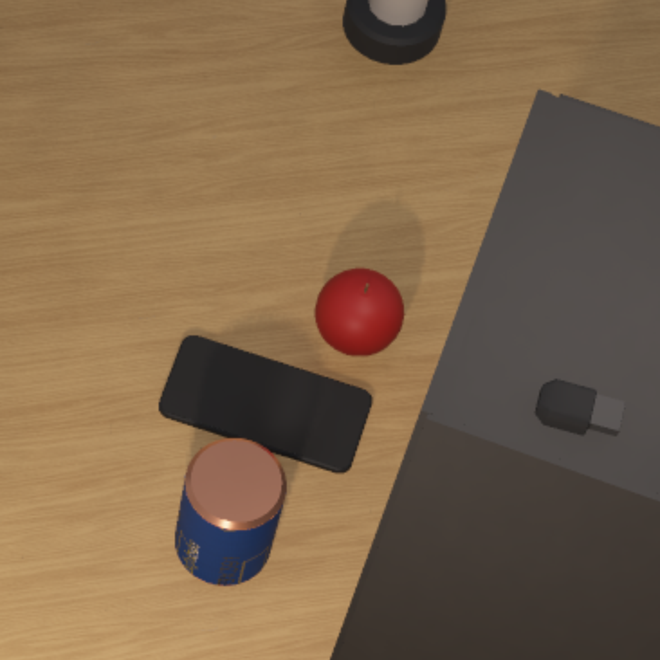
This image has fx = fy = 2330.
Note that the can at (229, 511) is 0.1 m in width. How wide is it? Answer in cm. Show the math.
Actual size = 10.0 cm (from the question)
There's nothing to calculate: the width is 10.0 cm.
